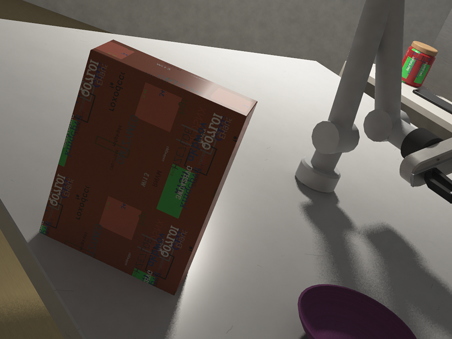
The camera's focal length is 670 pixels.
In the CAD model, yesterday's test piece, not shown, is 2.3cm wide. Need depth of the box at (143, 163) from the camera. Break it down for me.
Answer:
True size ~ 17.2 cm
Endpoints: (66, 135), (217, 197)
Size in pixels = sqrt((217 - 66)**2 + (197 - 135)**2) = 163 px
Distance from the camera = focal length * true size / size in pixels = 670 * 17.2 / 163 = 70.7 cm
